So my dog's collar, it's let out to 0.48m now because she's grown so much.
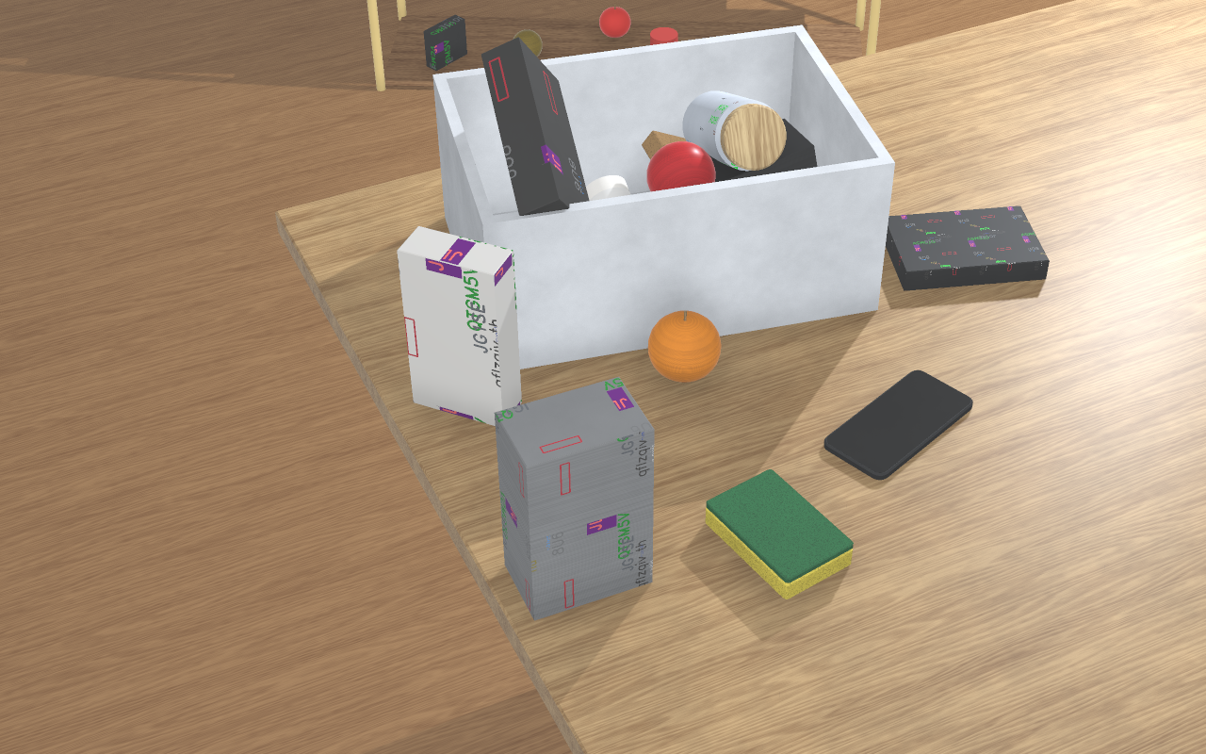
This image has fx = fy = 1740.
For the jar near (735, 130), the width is 0.06m.
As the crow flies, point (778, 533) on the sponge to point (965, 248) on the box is 0.45m.
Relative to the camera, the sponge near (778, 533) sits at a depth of 1.42m.
